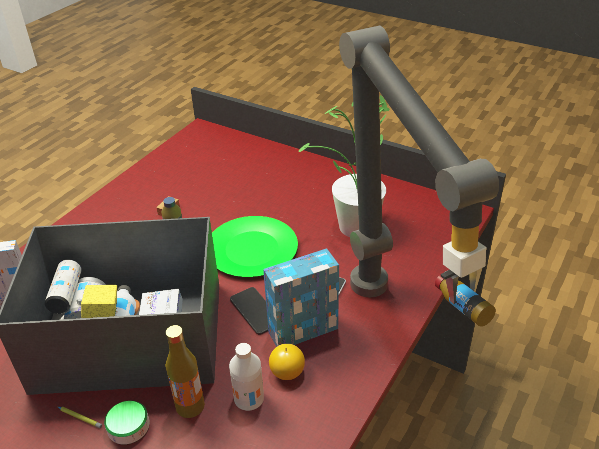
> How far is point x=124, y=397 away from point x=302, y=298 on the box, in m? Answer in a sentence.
It's about 0.4 m.
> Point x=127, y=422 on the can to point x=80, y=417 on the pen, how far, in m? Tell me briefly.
approx 0.1 m
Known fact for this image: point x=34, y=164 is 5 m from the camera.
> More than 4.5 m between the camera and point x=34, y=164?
Yep
